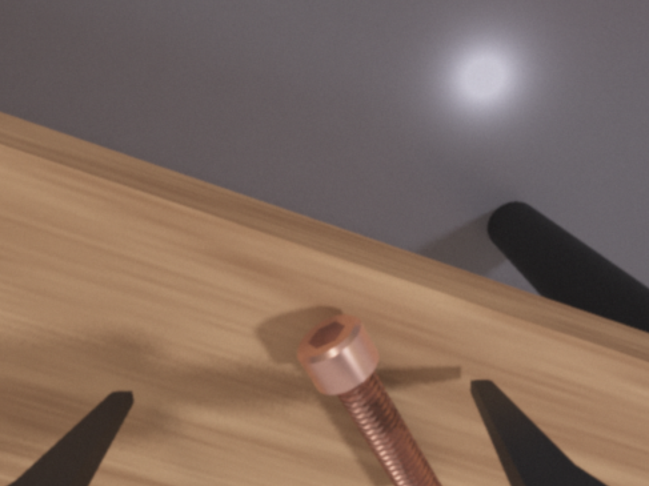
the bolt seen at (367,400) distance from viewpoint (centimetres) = 12
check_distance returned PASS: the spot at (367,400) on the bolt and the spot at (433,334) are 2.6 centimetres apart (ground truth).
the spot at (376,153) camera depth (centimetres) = 79.7
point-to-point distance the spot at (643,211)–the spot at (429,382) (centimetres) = 86.5
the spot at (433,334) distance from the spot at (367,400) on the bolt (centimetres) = 2.6
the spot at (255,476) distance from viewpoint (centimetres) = 14.9
